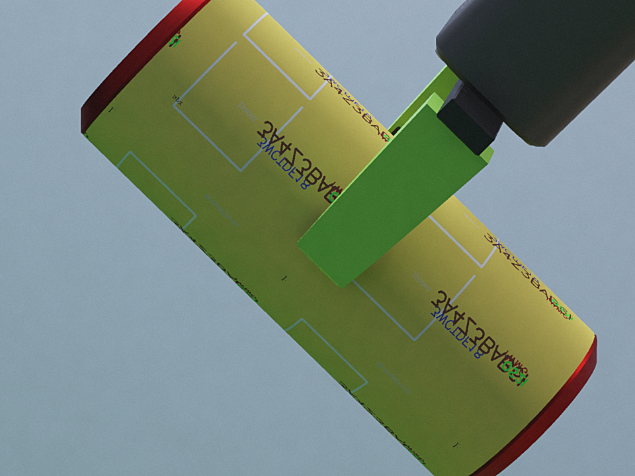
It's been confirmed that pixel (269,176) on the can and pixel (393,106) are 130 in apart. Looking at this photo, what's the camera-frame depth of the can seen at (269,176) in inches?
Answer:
23.9 in
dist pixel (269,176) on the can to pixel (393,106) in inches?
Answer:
130 in
